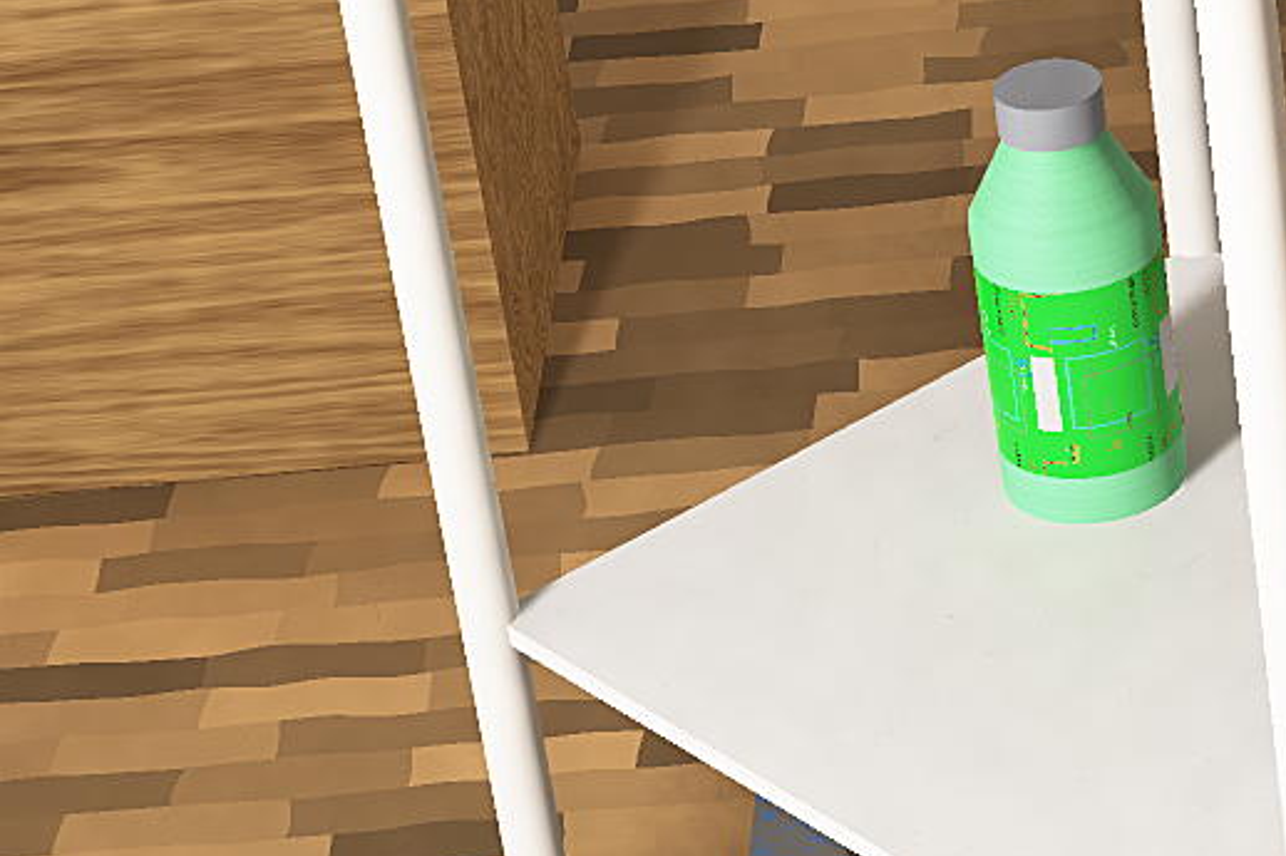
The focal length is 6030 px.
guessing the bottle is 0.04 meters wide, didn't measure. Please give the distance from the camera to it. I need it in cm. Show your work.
Physical size ~ 5.2 cm
Endpoints: (978, 303), (1165, 279)
Apparent size = sqrt((1165 - 978)**2 + (303 - 279)**2) = 189 px
Depth = focal length * physical size / apparent size = 6030 * 5.2 / 189 = 165.9 cm
